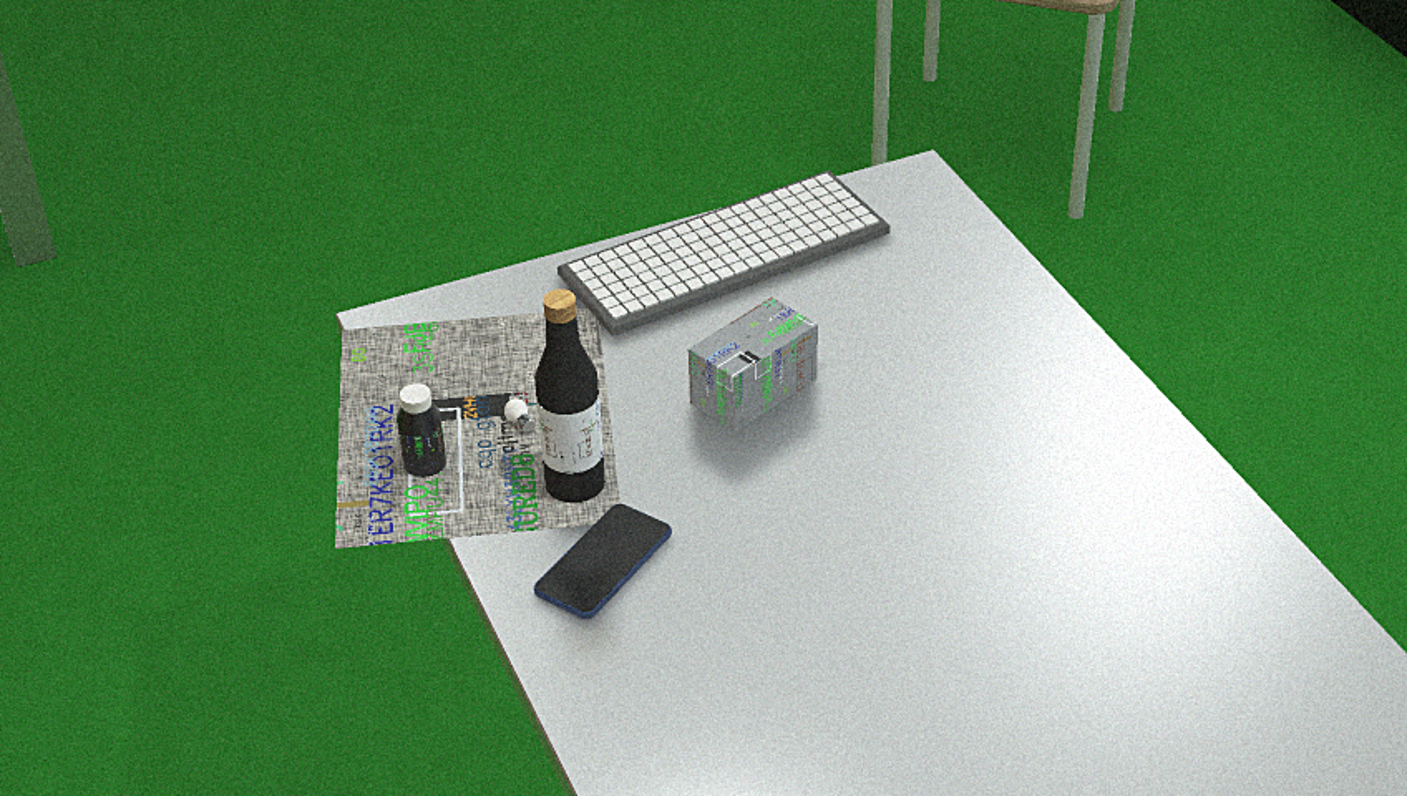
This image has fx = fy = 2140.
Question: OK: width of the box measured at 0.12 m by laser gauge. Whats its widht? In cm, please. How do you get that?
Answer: Actual span ≈ 12.0 cm (your figure)
So the width is 12.0 cm.
